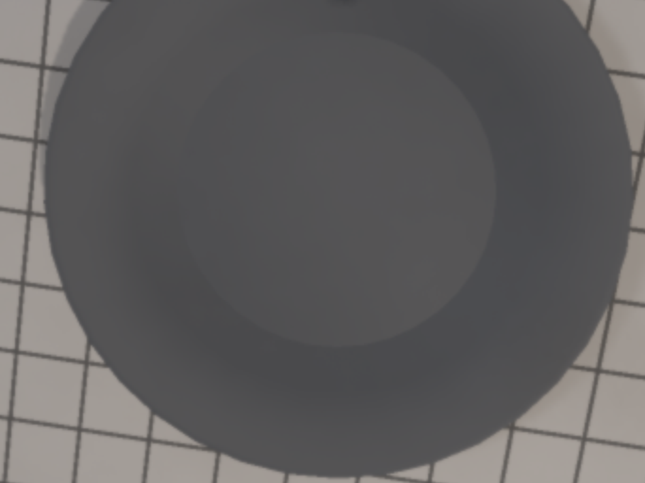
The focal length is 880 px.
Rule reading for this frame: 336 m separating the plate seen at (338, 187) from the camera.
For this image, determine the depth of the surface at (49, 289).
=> 354 millimetres
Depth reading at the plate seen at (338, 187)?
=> That 336 m doesn't fit this picture. I'd estimate 336 millimetres.
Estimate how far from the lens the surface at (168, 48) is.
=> 319 millimetres
